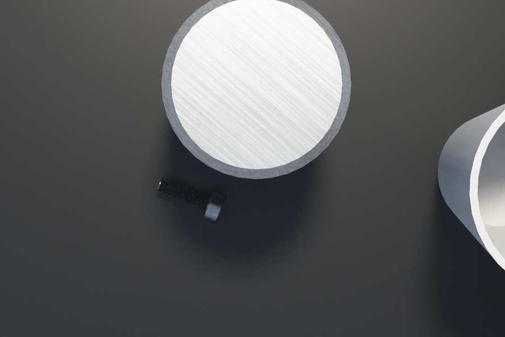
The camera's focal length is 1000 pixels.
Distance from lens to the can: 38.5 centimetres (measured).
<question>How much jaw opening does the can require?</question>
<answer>7.4 centimetres</answer>
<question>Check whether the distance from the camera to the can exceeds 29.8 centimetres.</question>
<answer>yes</answer>
